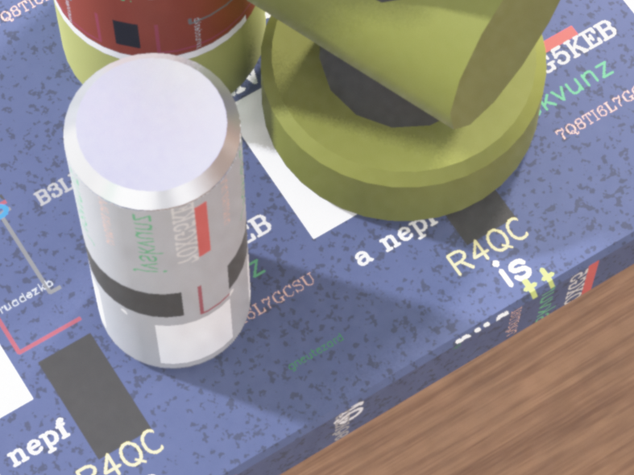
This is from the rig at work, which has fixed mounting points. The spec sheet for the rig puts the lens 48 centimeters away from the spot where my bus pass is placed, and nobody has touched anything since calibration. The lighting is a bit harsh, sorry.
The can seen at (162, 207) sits 67 centimeters from the camera.
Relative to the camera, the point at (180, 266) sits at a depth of 70 centimeters.
